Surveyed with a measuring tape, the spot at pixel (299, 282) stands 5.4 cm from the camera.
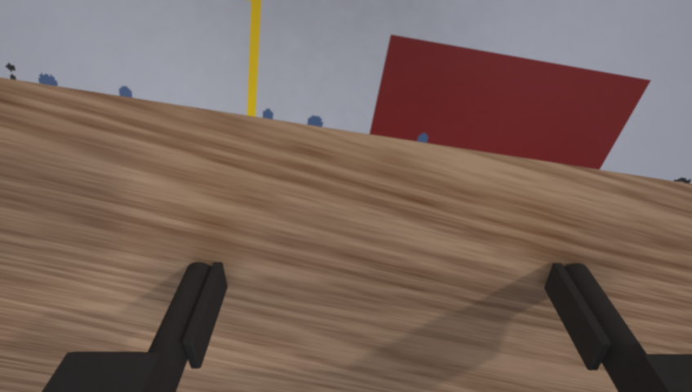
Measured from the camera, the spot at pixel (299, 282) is 5.4 cm away.
